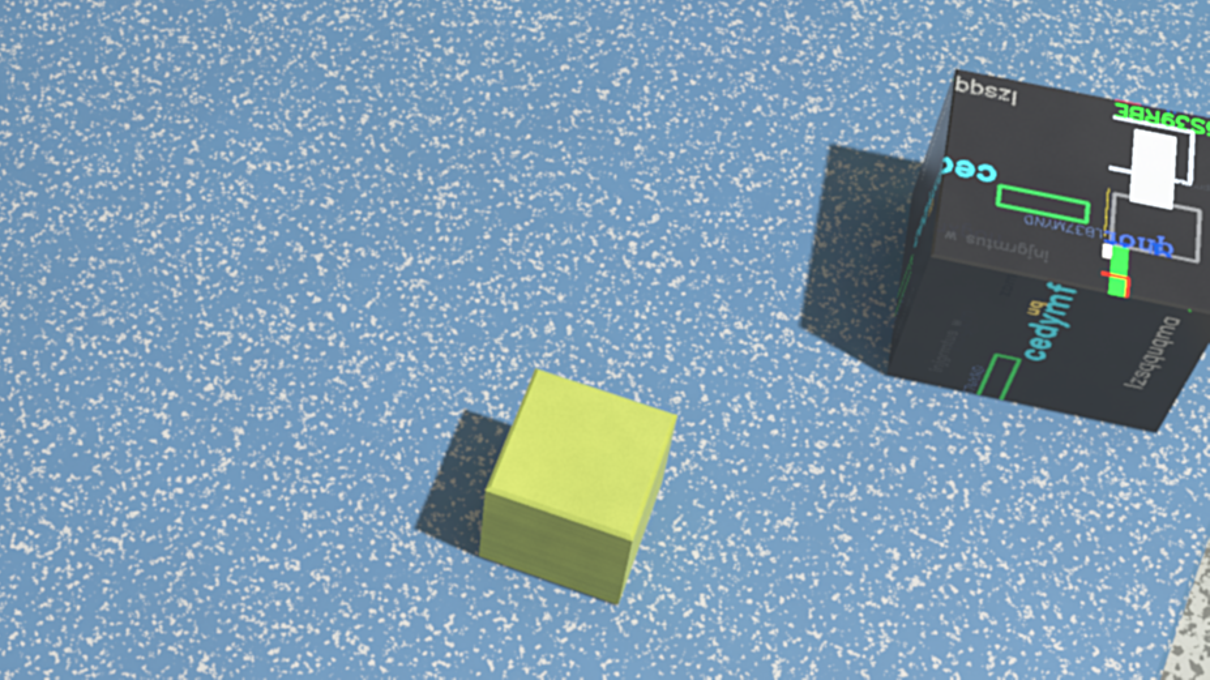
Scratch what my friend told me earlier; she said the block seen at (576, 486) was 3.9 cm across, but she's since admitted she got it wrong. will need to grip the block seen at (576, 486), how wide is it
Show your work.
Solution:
Distance from the camera ~ 67.7 cm
Opposite edges: (498, 457), (651, 511)
Size in pixels = sqrt((651 - 498)**2 + (511 - 457)**2) = 162 px
Focal length ~ 2250 px
Physical size = distance from the camera * size in pixels / focal length = 67.7 * 162 / 2250 = 4.9 cm
